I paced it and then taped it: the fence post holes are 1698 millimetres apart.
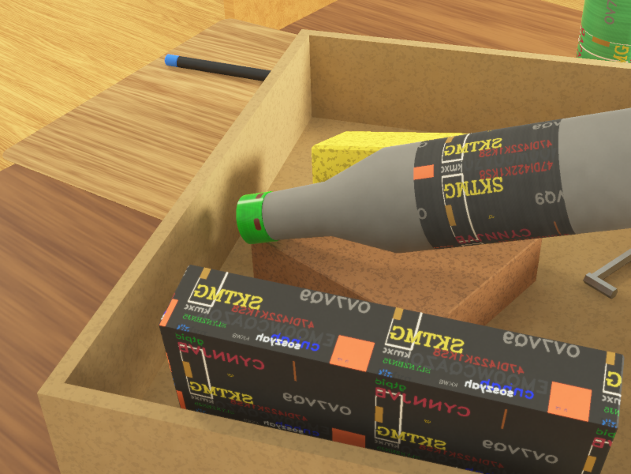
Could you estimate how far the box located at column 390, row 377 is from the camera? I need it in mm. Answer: 368 millimetres
